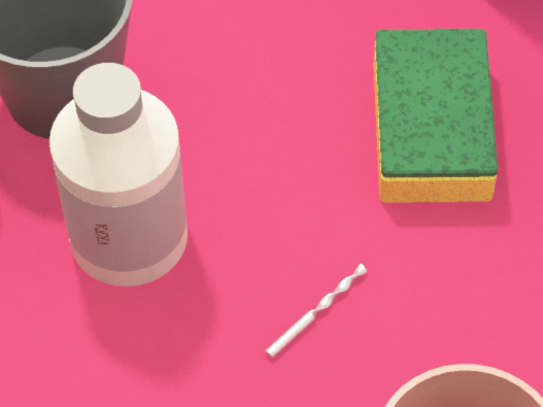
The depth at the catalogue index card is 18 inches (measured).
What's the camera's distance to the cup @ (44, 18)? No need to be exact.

about 38 inches

